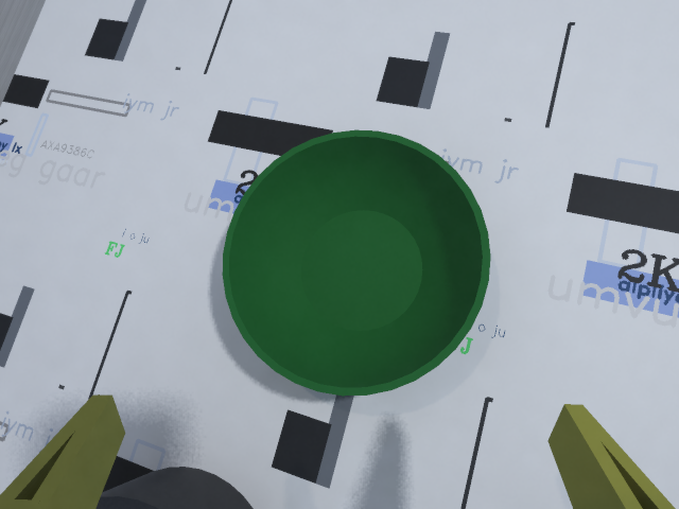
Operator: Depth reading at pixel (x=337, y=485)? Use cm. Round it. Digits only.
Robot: 20
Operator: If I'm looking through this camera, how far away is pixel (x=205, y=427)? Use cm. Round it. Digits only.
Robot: 22
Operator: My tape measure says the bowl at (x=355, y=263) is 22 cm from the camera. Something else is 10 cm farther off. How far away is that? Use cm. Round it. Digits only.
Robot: 32
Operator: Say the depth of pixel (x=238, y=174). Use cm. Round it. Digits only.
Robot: 25
